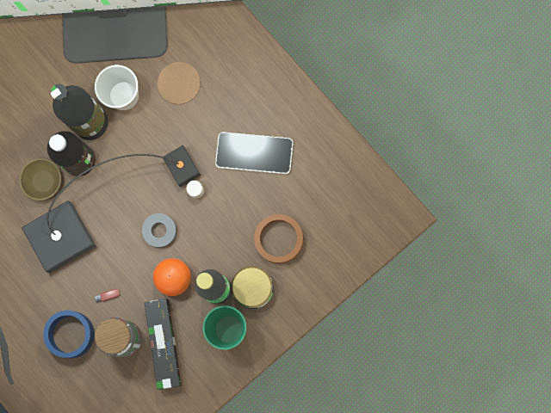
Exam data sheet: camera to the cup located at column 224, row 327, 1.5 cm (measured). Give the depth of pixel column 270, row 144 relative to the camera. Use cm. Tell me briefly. Approximately 282 cm.
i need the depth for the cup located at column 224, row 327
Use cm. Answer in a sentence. It looks closer to 278 cm, so I'd double-check that 1.5 cm.
